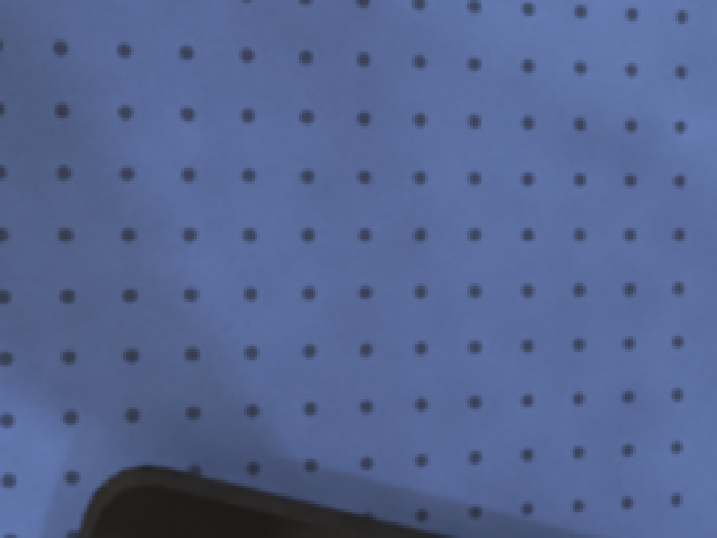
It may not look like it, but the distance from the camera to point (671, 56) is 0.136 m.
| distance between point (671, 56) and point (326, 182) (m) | 0.051 |
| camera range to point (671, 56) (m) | 0.136 |
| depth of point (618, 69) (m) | 0.134 |
